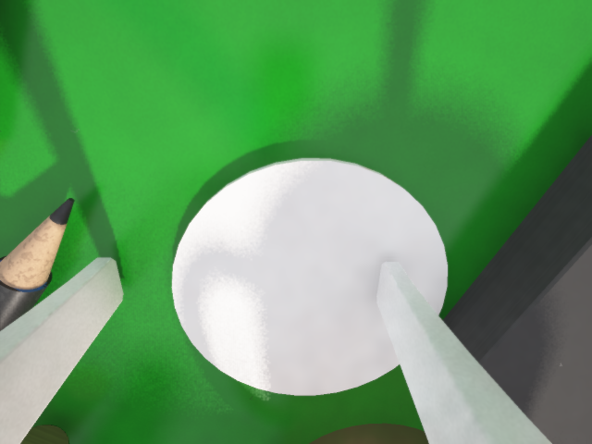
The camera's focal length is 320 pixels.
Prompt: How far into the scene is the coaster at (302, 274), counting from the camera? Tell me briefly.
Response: Depth: 4.3 inches.

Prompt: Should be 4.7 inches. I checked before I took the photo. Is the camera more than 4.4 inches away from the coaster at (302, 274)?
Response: yes

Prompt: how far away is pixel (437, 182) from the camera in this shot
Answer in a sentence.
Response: The depth is 4.4 inches.

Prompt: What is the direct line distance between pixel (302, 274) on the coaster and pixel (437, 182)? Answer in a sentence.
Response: I get 2.3 inches.

